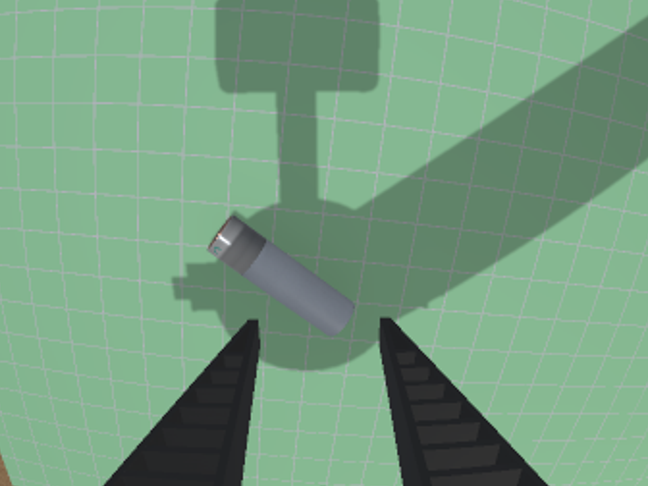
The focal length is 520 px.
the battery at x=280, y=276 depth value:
0.208 meters.
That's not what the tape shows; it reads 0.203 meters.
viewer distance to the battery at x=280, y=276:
0.203 meters.
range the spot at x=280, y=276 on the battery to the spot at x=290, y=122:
0.06 meters.
